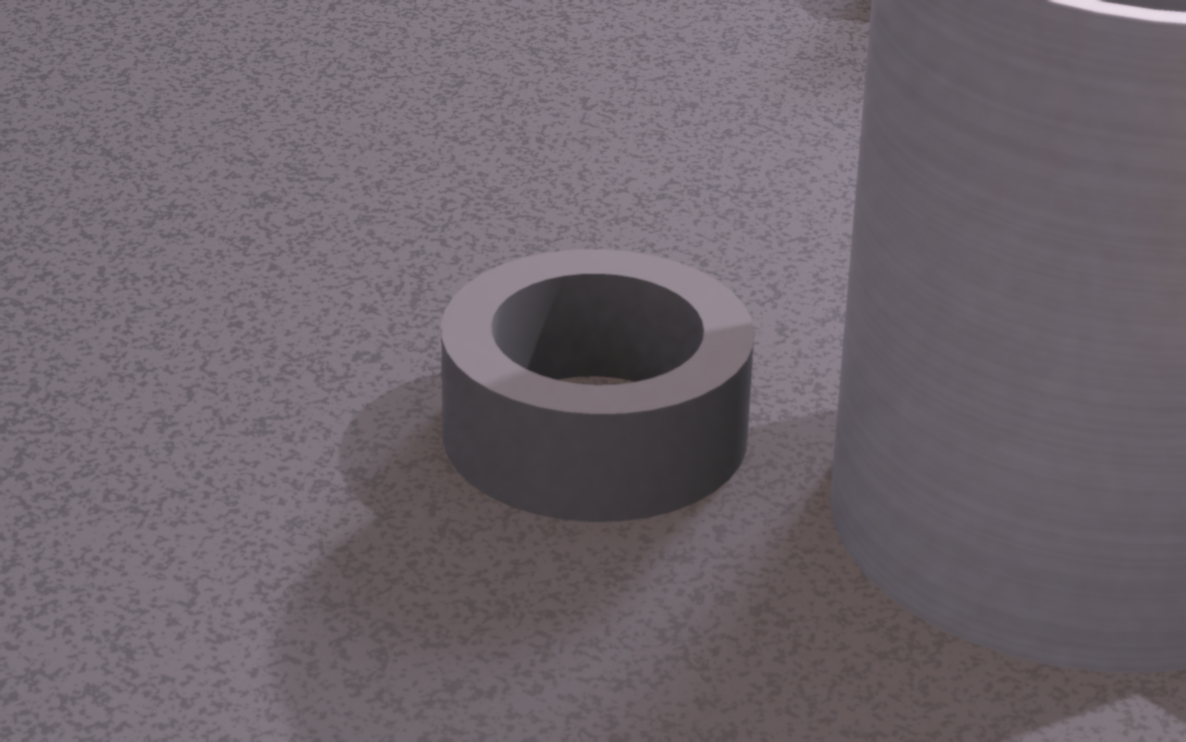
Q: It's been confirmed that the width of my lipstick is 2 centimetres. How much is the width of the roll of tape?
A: 4.6 centimetres.
